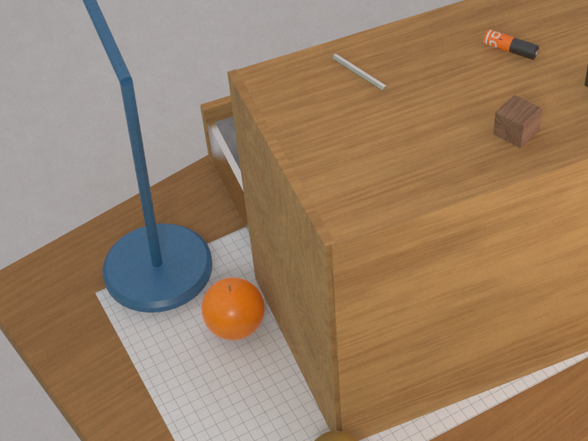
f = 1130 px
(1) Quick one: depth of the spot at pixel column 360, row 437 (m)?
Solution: 1.143
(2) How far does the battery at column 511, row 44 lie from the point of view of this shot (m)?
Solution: 1.048
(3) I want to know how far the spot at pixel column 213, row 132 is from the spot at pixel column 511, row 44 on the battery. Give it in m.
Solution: 0.422
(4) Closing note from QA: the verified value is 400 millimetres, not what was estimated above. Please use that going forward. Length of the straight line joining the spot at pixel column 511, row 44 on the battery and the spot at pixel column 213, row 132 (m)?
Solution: 0.4
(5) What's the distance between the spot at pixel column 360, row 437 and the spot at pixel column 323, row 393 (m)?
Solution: 0.059
